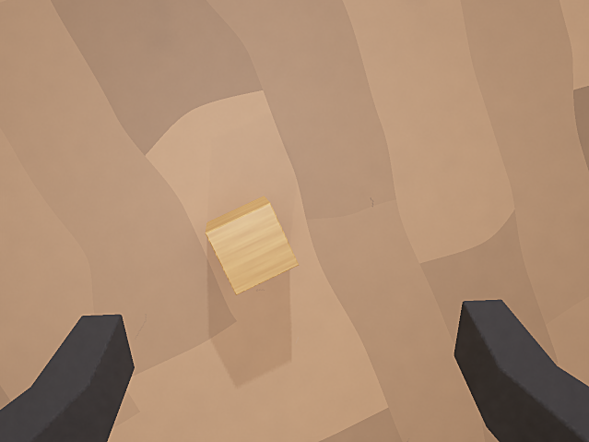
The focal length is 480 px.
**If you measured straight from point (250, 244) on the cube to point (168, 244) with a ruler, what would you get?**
3.7 cm

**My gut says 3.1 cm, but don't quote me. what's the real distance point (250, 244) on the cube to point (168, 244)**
3.7 cm

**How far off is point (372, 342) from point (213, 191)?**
8.9 cm

